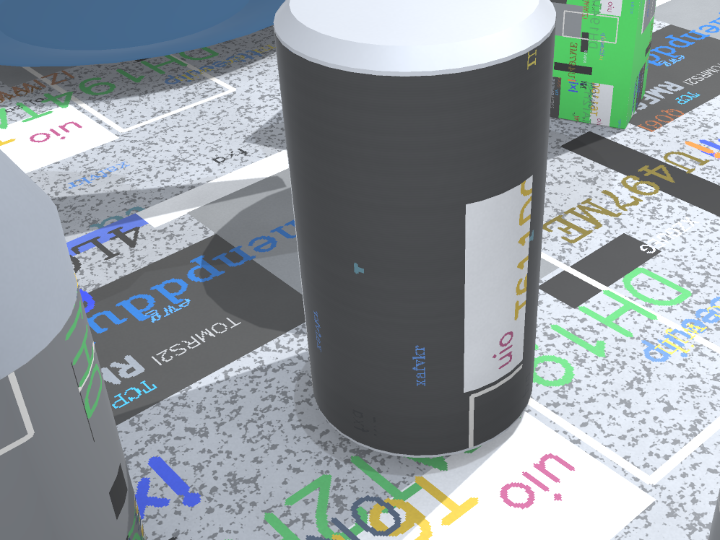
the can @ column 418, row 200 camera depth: 22.4 cm.
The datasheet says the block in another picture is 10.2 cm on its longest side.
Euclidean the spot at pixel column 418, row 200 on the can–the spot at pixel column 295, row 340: 11.1 cm.
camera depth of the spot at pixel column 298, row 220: 25.3 cm.
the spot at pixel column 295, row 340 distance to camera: 32.3 cm.
